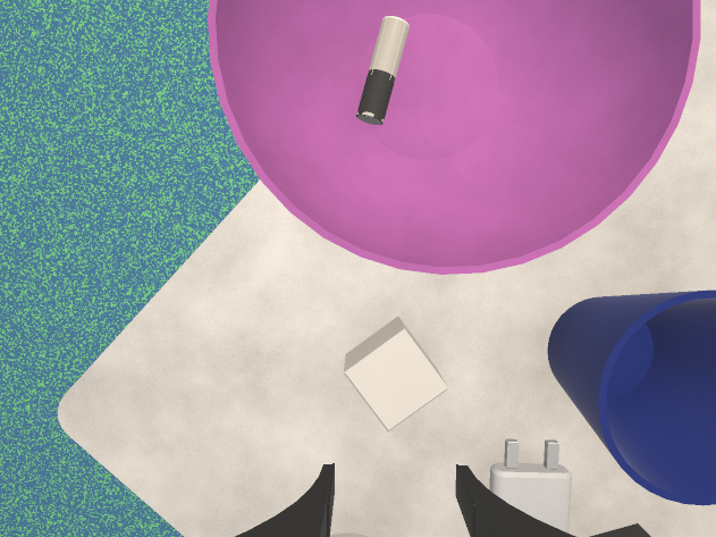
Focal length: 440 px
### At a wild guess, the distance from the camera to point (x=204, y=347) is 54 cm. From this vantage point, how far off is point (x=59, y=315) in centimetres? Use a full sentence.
Relative to the camera, point (x=59, y=315) sits at a depth of 24.8 cm.

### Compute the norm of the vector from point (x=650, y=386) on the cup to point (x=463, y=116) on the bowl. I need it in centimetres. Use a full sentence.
Between point (x=650, y=386) on the cup and point (x=463, y=116) on the bowl, the distance is 17.6 cm.

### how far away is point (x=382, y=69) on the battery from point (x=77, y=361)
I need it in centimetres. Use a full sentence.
The segment joining point (x=382, y=69) on the battery and point (x=77, y=361) has a length of 22.8 cm.

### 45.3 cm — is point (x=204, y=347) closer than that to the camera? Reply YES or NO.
YES

